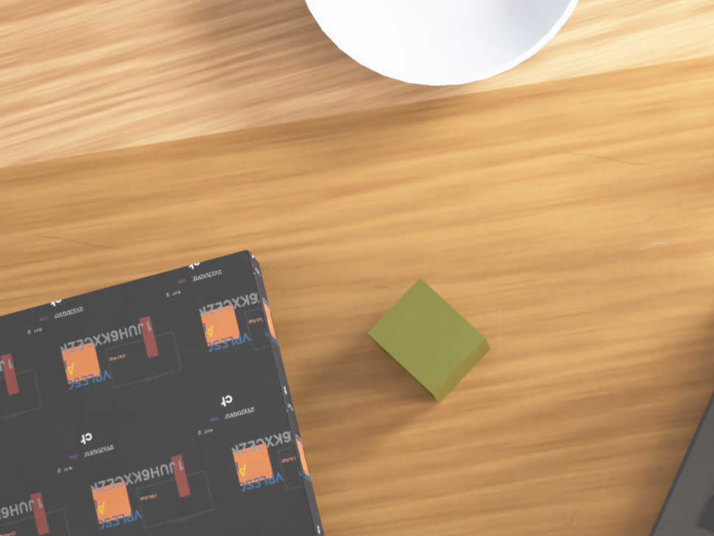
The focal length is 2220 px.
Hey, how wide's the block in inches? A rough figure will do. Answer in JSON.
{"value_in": 2}
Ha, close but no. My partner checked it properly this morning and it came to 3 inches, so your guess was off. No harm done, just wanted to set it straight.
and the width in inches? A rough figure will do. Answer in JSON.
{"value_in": 3}
